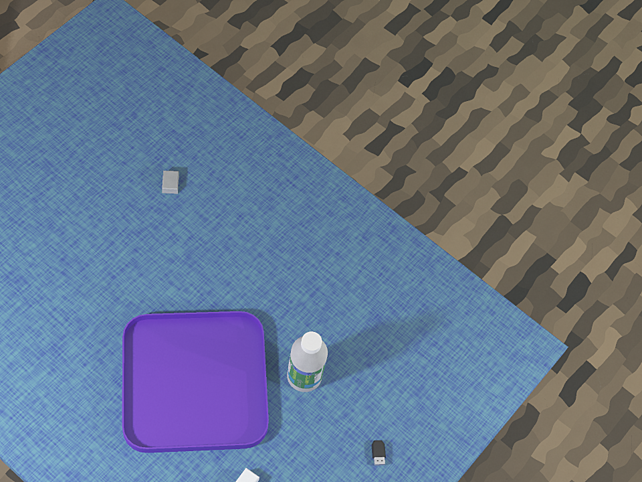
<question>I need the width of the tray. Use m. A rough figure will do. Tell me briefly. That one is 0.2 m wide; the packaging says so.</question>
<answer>0.2 m, going by the figure you gave.</answer>
